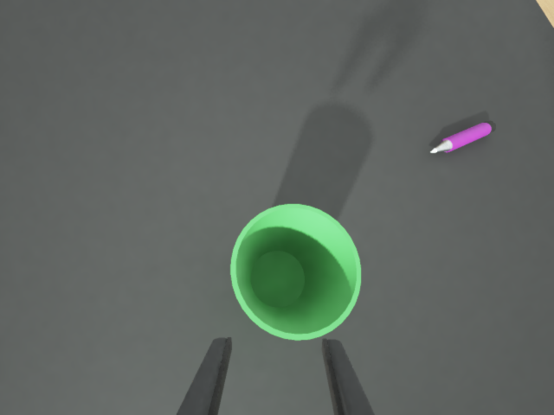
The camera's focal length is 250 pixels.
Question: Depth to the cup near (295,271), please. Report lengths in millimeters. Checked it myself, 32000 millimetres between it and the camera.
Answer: About 237 millimetres, going by the photo. Is 32000 millimetres a typo?

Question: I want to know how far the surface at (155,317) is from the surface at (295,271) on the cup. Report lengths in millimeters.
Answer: ~129 millimetres

